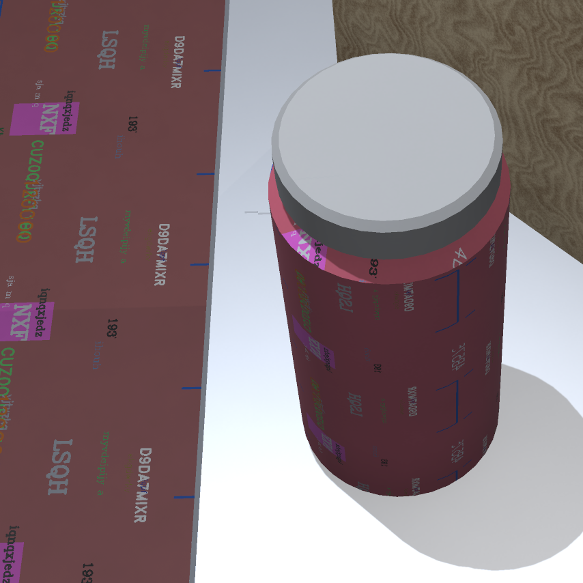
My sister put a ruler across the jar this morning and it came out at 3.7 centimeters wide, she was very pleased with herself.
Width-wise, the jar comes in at 3.7 centimeters.
